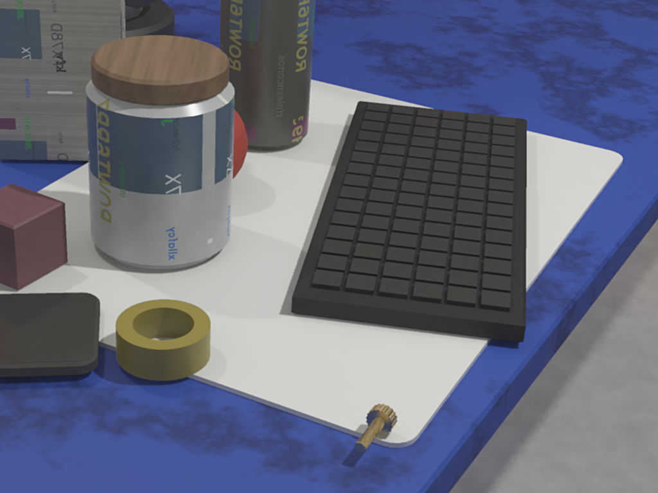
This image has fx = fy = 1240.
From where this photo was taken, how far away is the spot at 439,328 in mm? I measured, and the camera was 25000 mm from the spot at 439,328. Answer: 25000 mm can't be right. It looks like about 685 mm.
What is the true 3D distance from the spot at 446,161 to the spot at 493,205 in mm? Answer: 72 mm.
